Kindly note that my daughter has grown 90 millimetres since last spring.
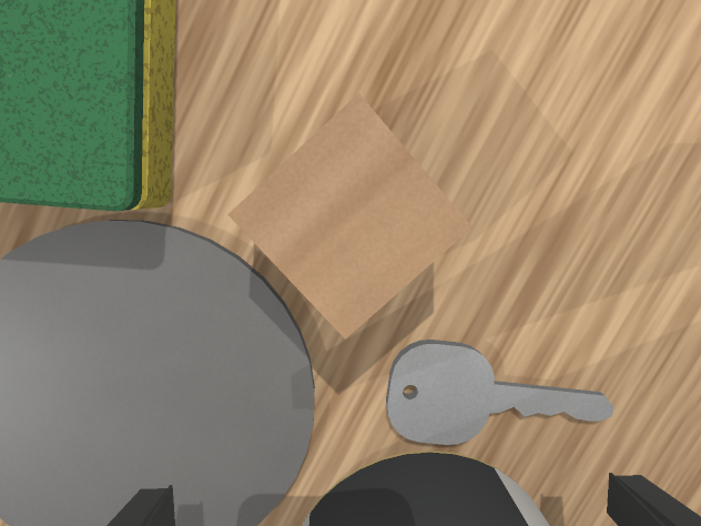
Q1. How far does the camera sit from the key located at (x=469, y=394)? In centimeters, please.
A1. 12

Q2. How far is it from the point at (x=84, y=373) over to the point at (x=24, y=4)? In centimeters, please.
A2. 8.1

